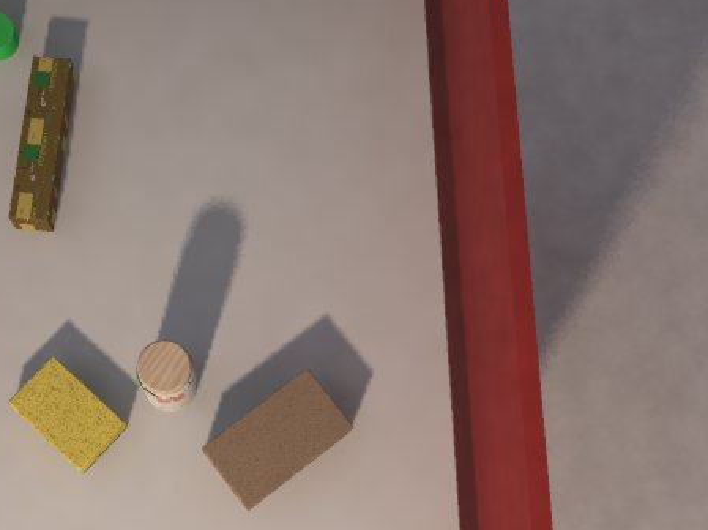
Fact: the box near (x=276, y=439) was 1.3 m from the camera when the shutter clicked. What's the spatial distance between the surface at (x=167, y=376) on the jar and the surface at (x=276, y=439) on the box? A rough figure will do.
0.16 m
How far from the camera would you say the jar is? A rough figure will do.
1.23 m
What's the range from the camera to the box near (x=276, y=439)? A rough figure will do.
1.3 m
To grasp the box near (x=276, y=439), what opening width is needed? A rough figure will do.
0.09 m
